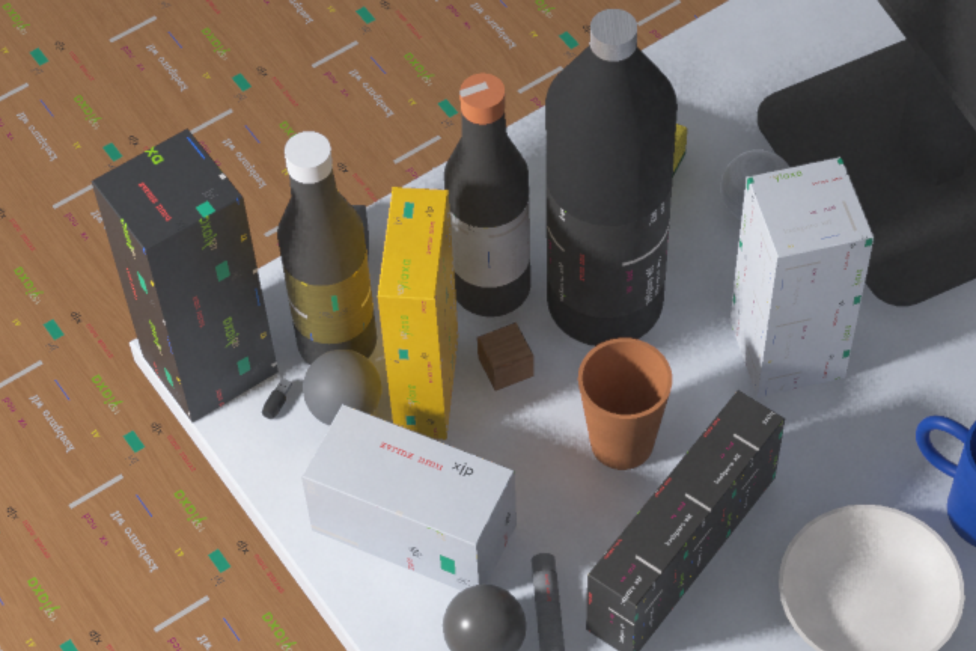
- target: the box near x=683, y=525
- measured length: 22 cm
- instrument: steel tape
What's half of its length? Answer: 11 cm.
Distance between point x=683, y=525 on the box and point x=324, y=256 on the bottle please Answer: 35 cm.
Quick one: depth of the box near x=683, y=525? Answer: 170 cm.
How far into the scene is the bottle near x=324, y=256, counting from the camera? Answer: 175 cm.
